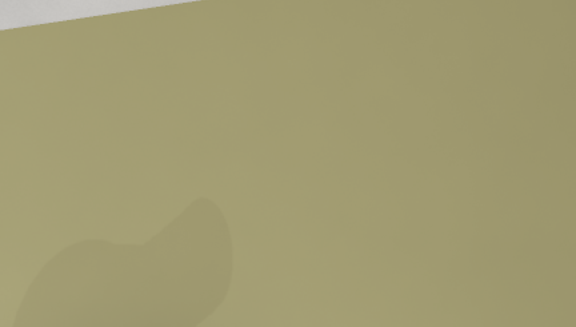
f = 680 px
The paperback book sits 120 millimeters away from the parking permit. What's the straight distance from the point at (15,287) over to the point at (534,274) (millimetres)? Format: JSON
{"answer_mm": 194}

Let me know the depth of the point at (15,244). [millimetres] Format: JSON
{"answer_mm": 258}

